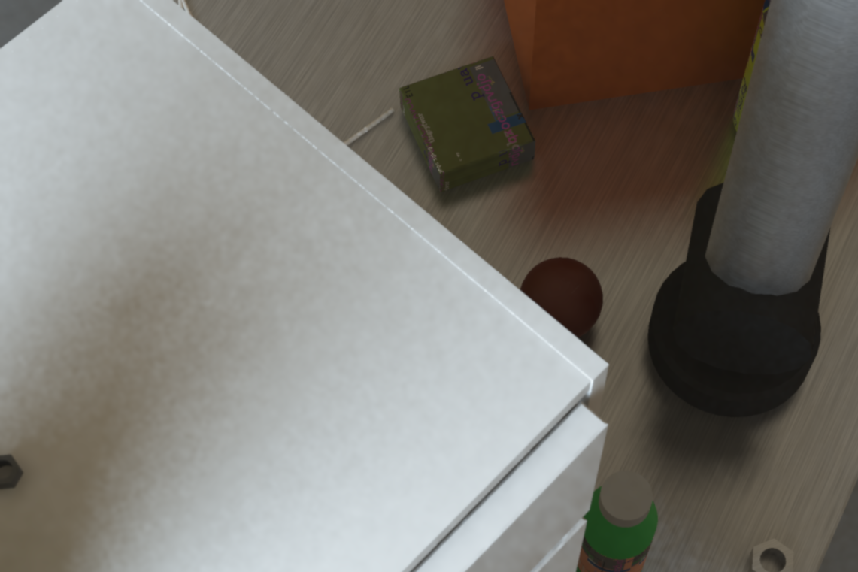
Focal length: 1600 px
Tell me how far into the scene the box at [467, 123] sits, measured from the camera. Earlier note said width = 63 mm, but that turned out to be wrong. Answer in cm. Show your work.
Real span ≈ 7.7 cm
Opposite edges: (416, 141), (517, 105)
Span in the image = √((517 − 416)² + (141 − 105)²) = 107 px
Distance = focal length × real span ÷ span in the image = 1600 × 7.7 ÷ 107 = 115.1 cm
